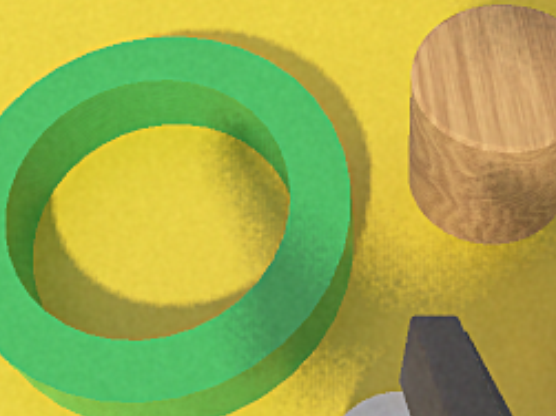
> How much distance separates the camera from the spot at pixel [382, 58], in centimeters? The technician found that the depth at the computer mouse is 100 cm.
29.5 centimetres
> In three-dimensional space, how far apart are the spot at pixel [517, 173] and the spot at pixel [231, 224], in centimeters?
8.2 centimetres
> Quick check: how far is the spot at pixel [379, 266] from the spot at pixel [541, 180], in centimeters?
5 centimetres
